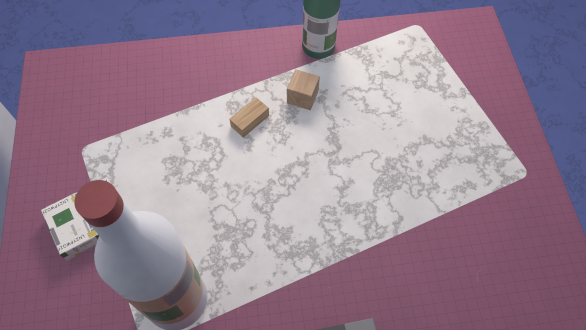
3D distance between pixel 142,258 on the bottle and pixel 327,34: 45 cm
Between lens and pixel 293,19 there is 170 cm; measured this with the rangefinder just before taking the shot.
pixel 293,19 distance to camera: 170 cm
